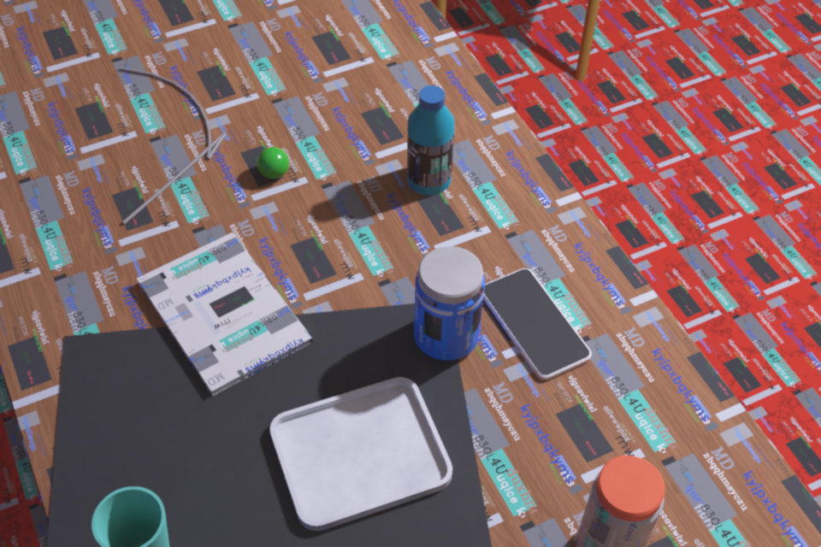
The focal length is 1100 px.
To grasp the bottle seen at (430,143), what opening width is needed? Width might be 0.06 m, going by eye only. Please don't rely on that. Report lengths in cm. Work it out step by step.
Depth ~ 131.8 cm
Endpoints: (407, 139), (453, 141)
Size in the image = sqrt((453 - 407)**2 + (141 - 139)**2) = 46 px
Actual size = depth * size in the image / focal length = 131.8 * 46 / 1100 = 5.5 cm
